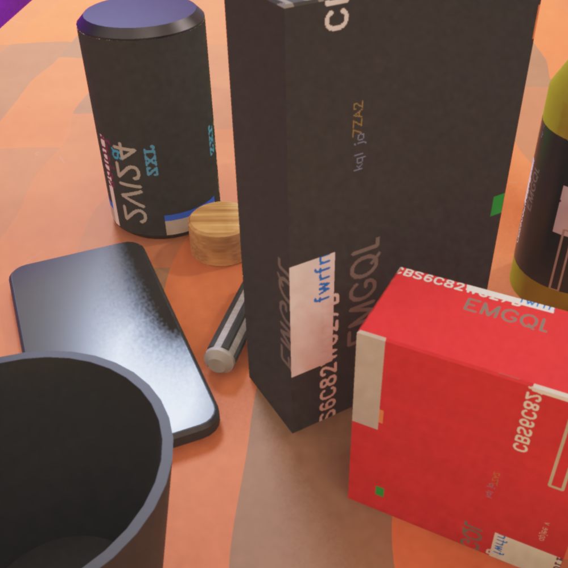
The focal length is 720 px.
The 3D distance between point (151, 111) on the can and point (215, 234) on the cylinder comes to 7.1 cm.
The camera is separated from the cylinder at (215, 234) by 38.7 cm.
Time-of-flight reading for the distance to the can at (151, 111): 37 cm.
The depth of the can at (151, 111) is 37 cm.
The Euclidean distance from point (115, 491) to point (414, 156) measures 15.4 cm.
